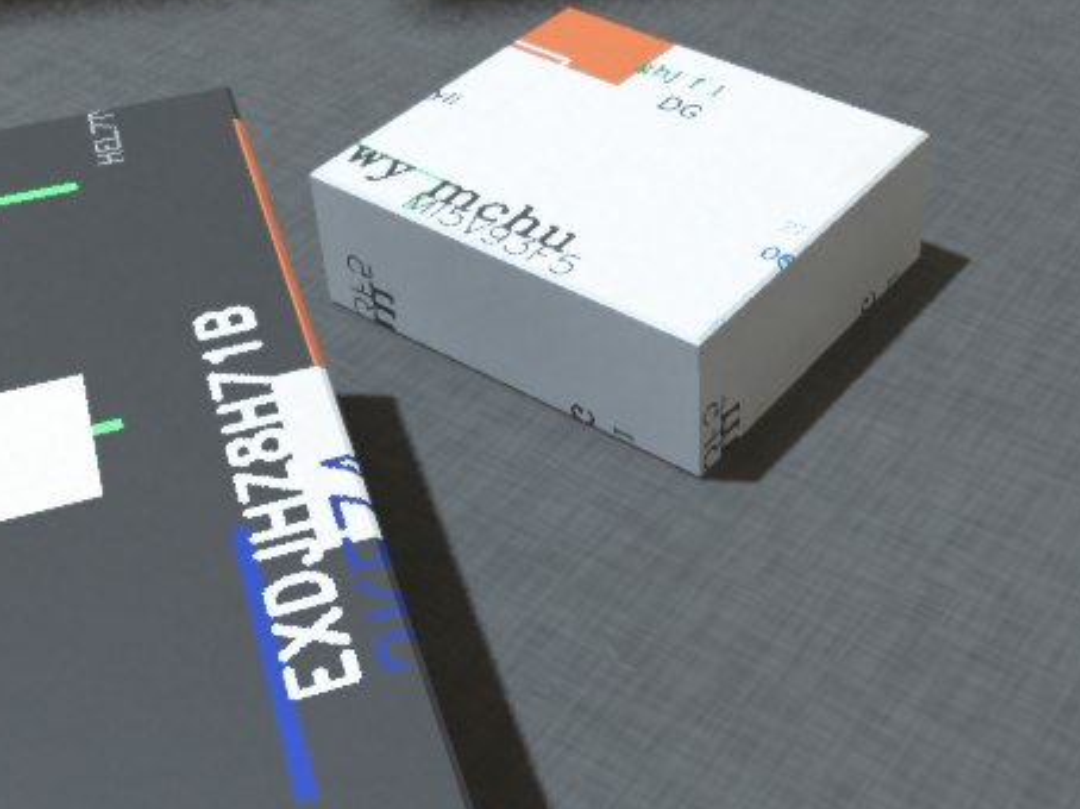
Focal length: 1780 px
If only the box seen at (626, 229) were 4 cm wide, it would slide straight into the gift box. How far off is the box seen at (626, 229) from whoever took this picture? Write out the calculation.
Real size: about 9.0 cm
Opposite edges: (409, 111), (851, 323)
Apparent size = sqrt((851 - 409)^2 + (323 - 111)^2) = 490 px
Depth = focal length * real size / apparent size = 1780 * 9.0 / 490 = 32.7 cm
